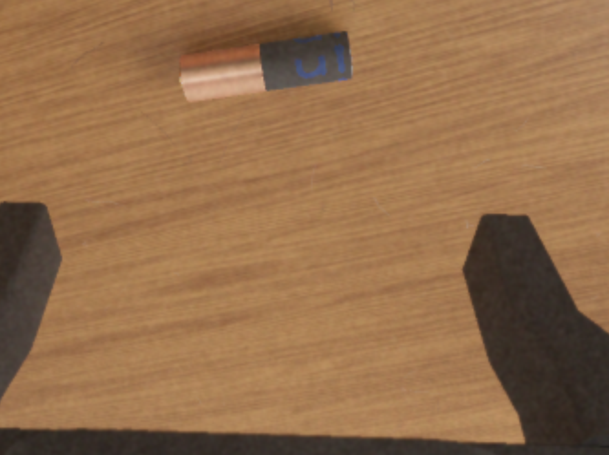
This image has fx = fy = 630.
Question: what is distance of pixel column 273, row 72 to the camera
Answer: 177 mm

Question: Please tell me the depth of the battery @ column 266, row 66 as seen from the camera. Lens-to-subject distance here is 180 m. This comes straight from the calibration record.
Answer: It looks closer to 177 mm, so I'd double-check that 180 m.

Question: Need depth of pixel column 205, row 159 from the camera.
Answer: 219 mm

